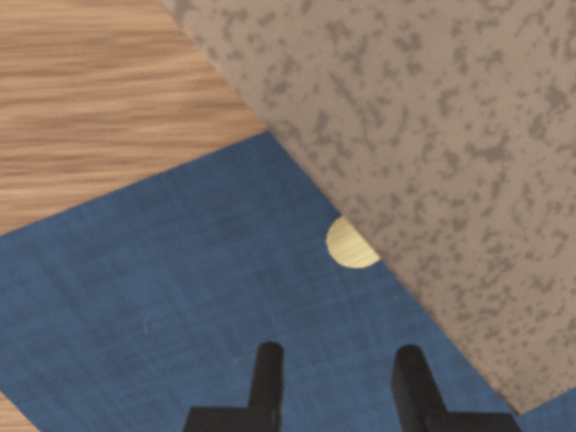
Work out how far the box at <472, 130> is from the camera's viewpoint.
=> 47 millimetres
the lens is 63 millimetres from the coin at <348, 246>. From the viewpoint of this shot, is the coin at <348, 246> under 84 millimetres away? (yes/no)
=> Yes
